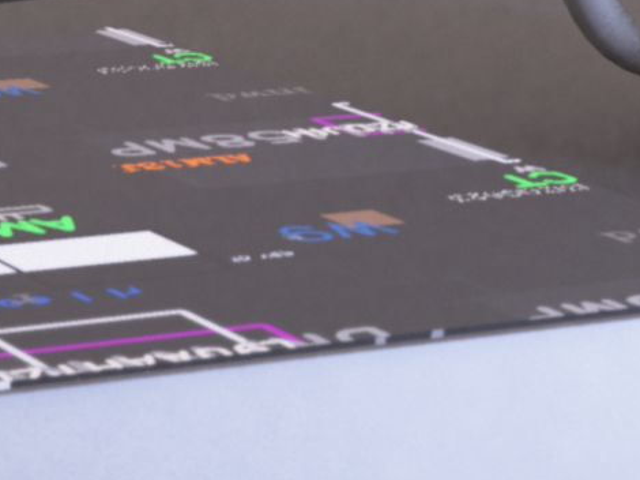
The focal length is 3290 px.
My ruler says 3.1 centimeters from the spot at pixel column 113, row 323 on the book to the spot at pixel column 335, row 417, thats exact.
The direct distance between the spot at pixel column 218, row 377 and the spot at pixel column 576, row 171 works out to 27.1 centimeters.
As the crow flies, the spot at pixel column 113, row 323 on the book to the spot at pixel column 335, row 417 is 3.1 centimeters.
